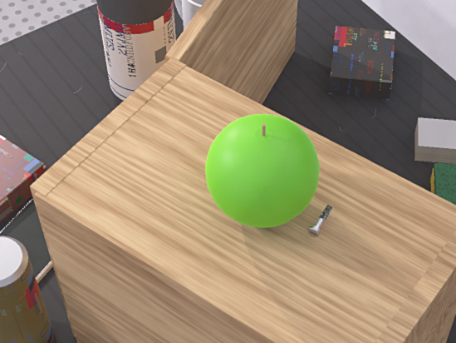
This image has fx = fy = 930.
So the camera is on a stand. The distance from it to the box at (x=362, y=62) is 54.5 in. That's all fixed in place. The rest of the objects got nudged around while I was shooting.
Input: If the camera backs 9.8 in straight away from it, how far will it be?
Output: 64.3 in
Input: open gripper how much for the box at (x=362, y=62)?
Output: Around 3.5 in
